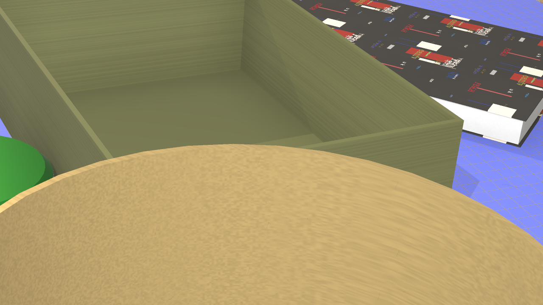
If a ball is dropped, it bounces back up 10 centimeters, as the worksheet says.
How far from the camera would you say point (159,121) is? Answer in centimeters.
Approx. 64.5cm.

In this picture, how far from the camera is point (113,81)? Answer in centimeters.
Approx. 68.5cm.

